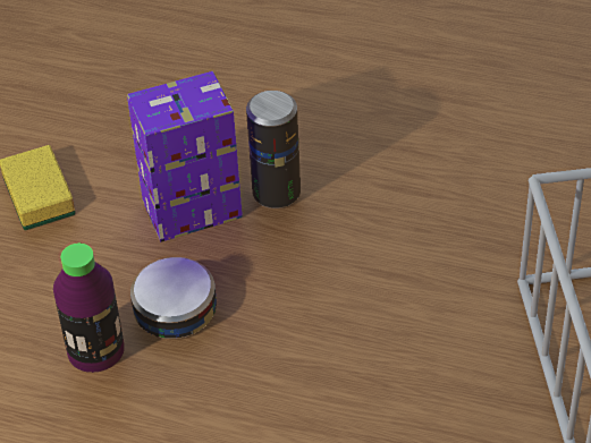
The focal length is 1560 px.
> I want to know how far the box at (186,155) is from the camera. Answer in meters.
Roughly 1.6 m.
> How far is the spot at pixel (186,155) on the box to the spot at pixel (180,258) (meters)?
Roughly 0.11 m.
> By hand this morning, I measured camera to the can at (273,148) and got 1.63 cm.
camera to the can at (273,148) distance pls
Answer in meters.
About 1.63 m, going by the photo. Is 1.63 cm a typo?
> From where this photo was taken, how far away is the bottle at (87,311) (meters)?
Roughly 1.5 m.
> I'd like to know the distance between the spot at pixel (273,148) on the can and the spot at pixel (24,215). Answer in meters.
Roughly 0.28 m.
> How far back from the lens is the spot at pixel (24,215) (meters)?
Roughly 1.68 m.
